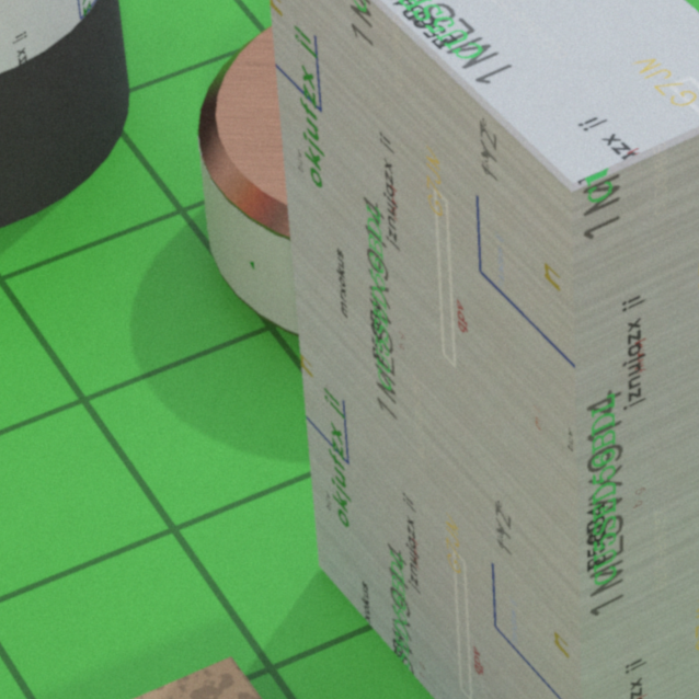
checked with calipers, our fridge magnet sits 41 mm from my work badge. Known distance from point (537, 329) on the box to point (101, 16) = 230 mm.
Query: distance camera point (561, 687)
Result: About 649 mm
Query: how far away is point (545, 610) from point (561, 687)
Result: About 16 mm
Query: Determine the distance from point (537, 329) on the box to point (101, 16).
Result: 230 mm
